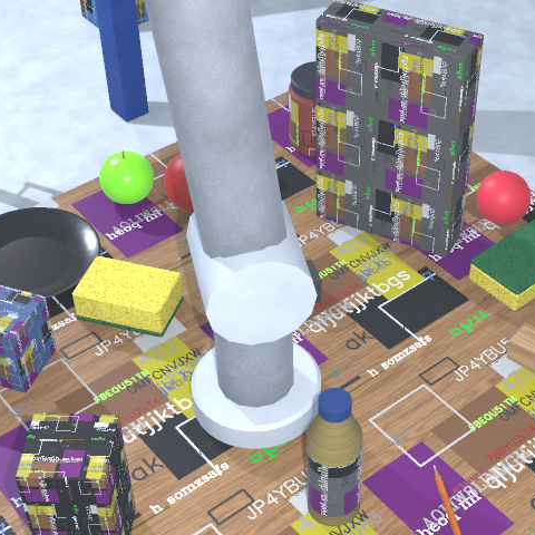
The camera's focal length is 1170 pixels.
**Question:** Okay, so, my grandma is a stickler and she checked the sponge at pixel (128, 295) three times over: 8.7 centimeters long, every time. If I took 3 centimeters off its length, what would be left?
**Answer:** Going by the figure you gave, it's 5.7 centimeters.

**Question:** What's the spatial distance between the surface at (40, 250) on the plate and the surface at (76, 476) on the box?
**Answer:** 36.3 centimeters

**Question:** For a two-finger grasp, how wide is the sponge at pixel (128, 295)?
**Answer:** 5.8 centimeters

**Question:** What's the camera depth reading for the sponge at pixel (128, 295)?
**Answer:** The depth is 98.1 centimeters.

